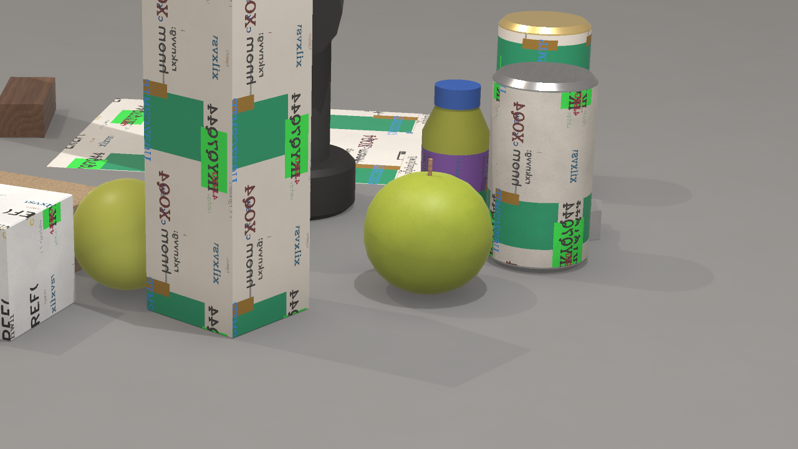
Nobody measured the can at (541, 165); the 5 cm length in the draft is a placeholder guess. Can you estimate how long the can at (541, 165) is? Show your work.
Depth ≈ 115.7 cm
Endpoints: (534, 272), (546, 61)
Apparent size = √((546 − 534)² + (272 − 61)²) = 211 px
Focal length ≈ 1850 px
Physical size = depth × apparent size ÷ focal length = 115.7 × 211 ÷ 1850 = 13.2 cm
